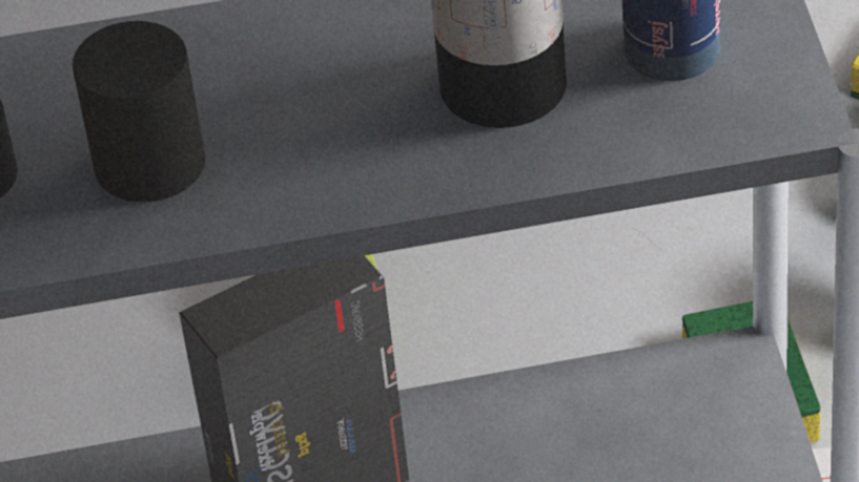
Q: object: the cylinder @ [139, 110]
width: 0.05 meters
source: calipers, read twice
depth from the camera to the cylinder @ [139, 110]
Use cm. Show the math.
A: True size = 5.0 cm (your figure)
Opposite edges: (84, 122), (194, 100)
Apparent size = √((194 − 84)² + (122 − 100)²) = 112 px
Focal length ≈ 3340 px
Distance from the camera = focal length × true size ÷ apparent size = 3340 × 5.0 ÷ 112 = 149.1 cm
